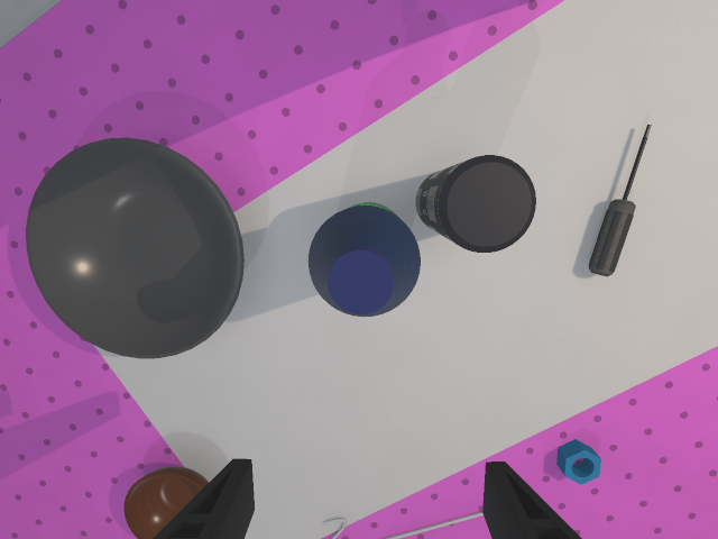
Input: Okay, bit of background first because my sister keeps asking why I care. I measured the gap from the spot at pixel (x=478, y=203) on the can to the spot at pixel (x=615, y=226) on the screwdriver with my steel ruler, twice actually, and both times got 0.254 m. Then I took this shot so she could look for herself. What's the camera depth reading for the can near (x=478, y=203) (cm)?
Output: It's 29 cm away.
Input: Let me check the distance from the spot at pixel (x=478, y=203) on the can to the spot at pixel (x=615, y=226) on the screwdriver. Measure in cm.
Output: Using the given value, 25.4 cm.
